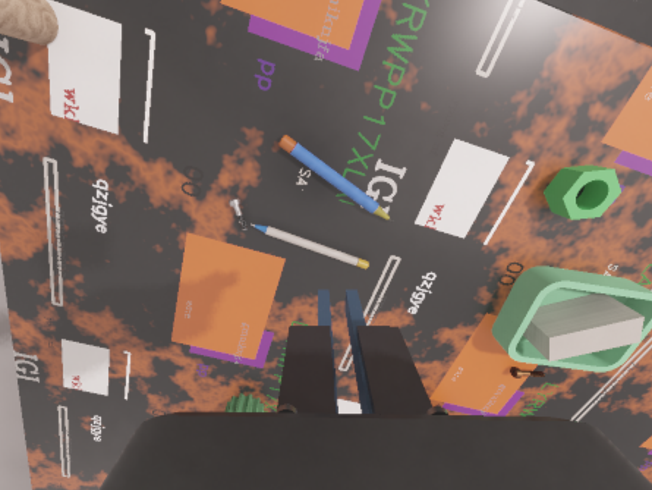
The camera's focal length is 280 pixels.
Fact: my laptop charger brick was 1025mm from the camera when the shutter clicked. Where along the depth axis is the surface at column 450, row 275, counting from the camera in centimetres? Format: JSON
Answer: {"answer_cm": 28}
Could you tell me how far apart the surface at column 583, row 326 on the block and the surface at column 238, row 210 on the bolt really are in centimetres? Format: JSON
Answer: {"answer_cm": 32}
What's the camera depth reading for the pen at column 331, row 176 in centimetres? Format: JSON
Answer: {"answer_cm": 22.4}
